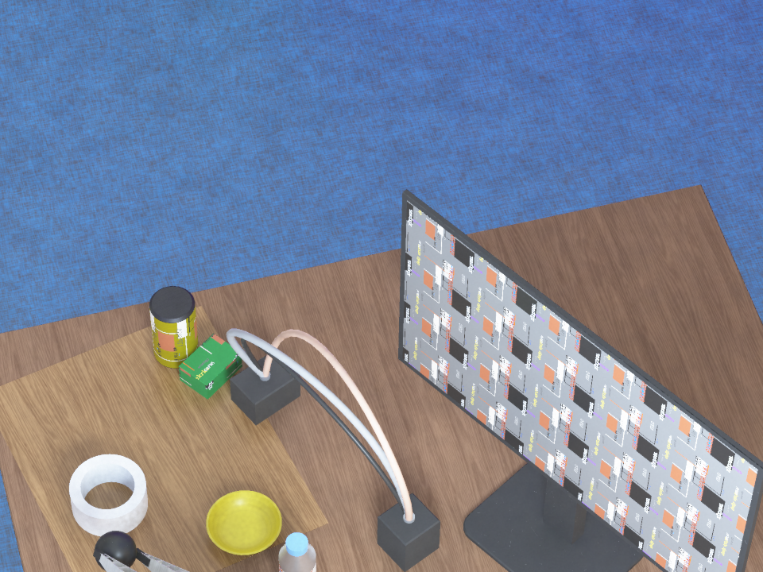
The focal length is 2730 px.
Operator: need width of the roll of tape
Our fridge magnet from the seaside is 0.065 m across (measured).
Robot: 0.11 m.
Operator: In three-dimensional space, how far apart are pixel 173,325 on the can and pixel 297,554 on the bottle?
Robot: 0.42 m.
